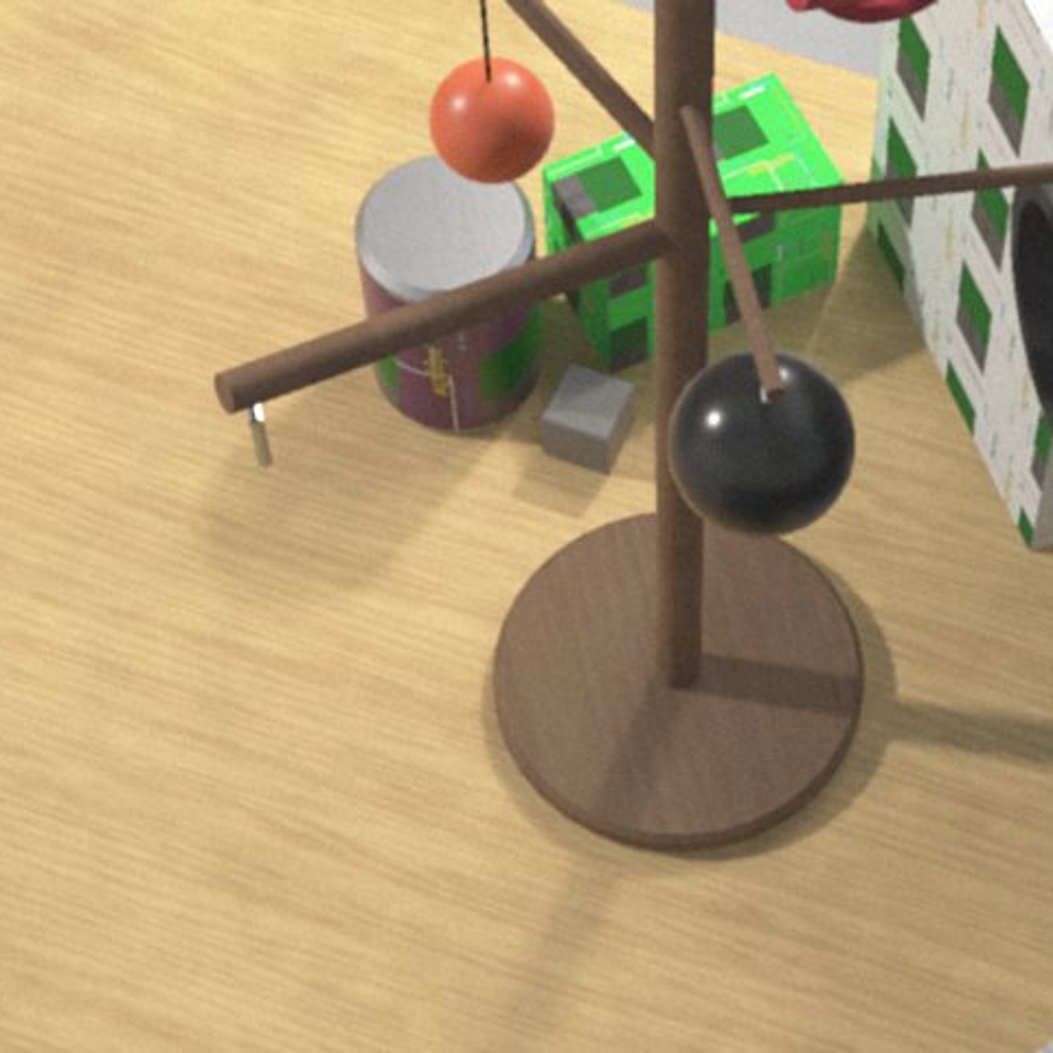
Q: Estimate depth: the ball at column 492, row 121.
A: 1080 millimetres.
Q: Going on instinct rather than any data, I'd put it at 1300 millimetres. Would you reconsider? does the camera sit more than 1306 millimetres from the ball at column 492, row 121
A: Nope.
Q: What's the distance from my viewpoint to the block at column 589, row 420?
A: 1382 millimetres.
